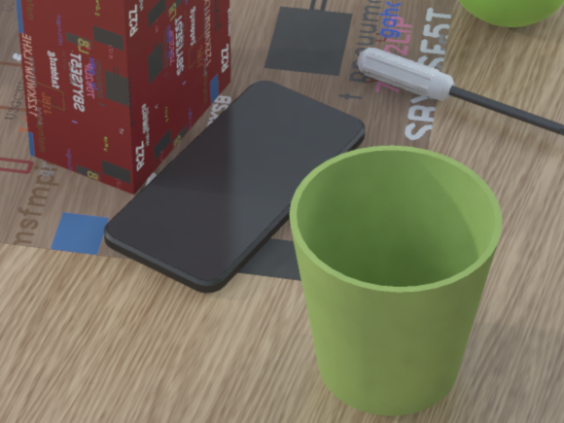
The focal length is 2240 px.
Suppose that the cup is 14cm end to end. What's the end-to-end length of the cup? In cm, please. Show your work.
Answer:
True size ~ 14.0 cm (your figure)
So the length is 14.0 cm.
